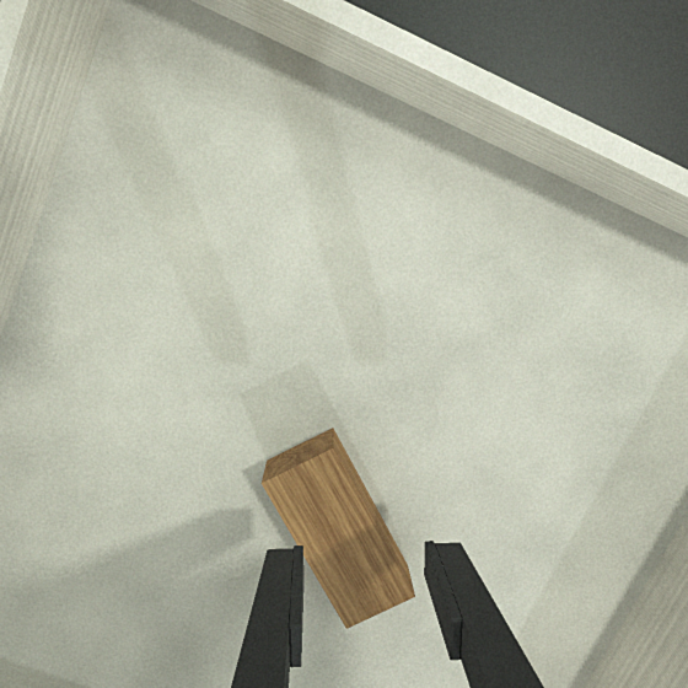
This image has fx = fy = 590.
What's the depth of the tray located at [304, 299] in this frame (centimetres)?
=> About 16.1 cm.
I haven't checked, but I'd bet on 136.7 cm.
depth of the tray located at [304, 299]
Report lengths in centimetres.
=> 16.1 cm or so.
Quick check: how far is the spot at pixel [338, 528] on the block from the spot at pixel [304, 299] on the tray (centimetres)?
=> They're about 6.2 cm apart.
